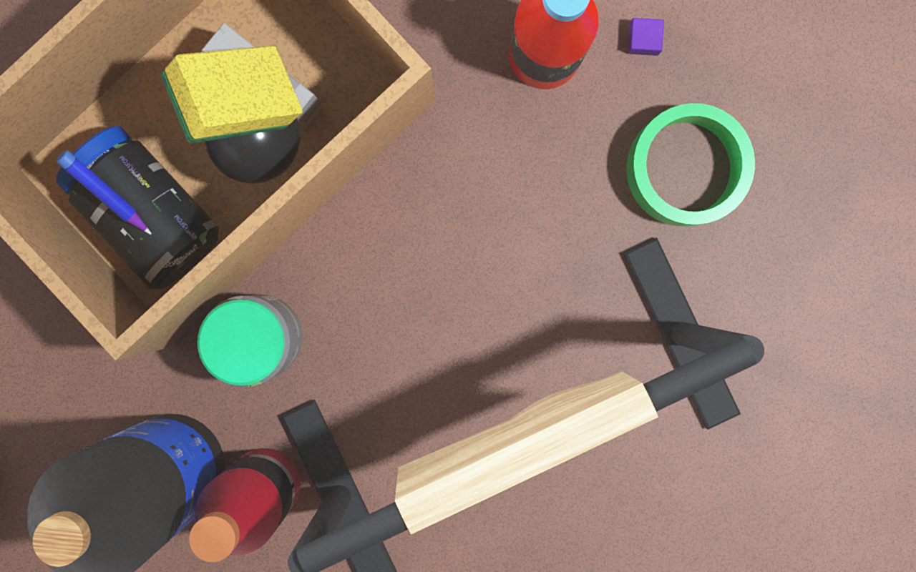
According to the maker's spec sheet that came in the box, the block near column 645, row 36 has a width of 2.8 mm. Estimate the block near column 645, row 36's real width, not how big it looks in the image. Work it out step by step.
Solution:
2.8 mm can't be right, so I'll go by the picture.
Distance ≈ 107.3 cm
Edge pixels: (628, 35), (662, 37)
Size in the image = √((662 - 628)² + (37 - 35)²) = 34 px
Focal length ≈ 1330 px
True size = distance · size in the image / focal length = 107.3 · 34 / 1330 = 2.7 cm
